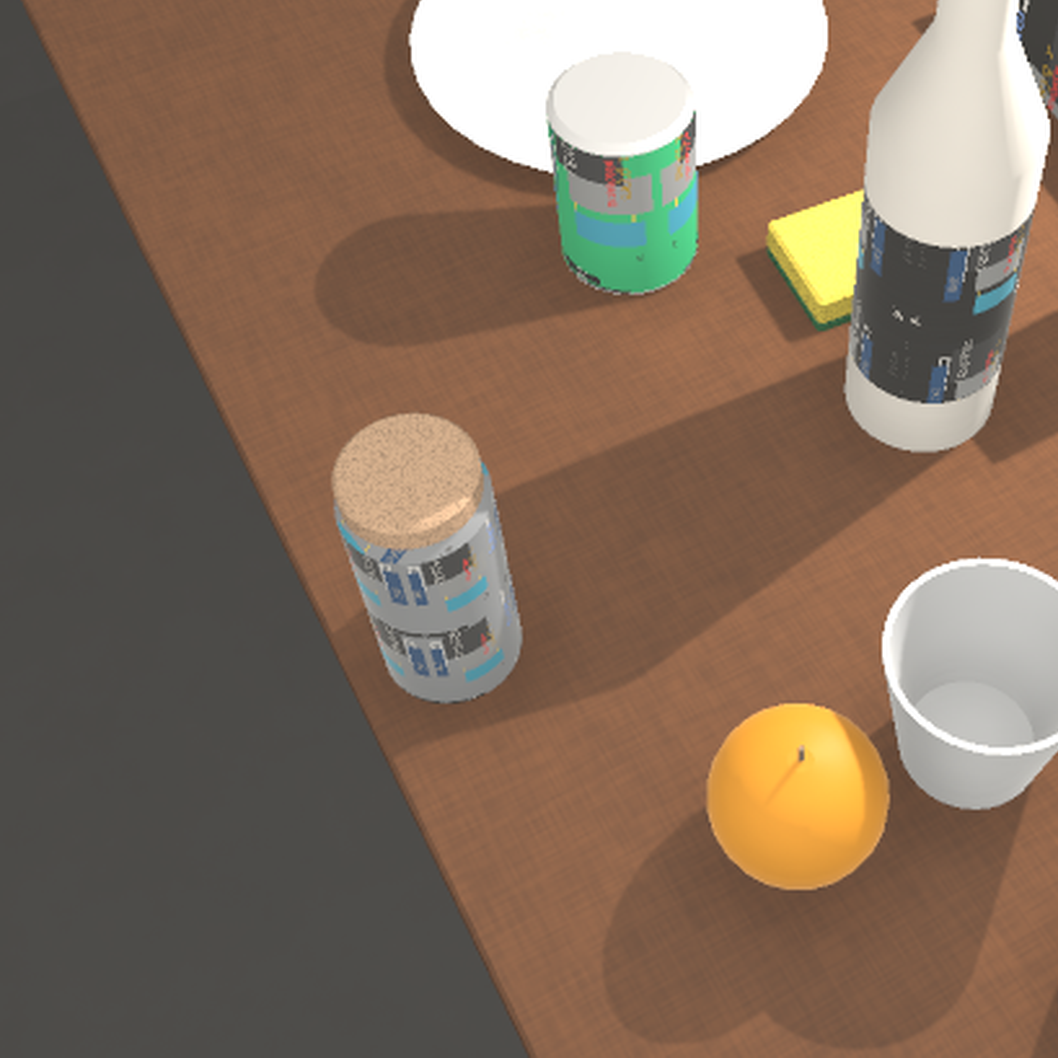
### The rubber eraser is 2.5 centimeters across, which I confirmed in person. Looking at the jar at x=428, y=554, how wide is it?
5.8 centimeters

